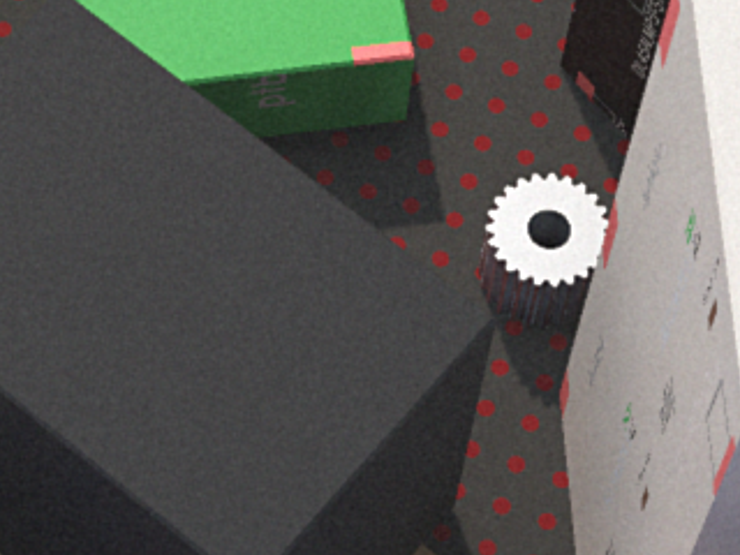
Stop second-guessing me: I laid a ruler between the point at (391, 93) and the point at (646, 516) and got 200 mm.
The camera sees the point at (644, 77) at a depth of 936 mm.
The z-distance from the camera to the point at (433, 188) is 961 mm.
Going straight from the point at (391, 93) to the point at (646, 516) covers 200 mm.
